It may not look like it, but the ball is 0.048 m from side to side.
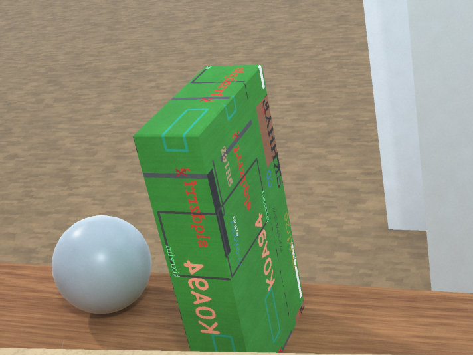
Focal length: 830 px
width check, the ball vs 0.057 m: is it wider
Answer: nope
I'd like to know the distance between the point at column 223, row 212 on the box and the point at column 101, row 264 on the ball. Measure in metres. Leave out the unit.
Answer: 0.108
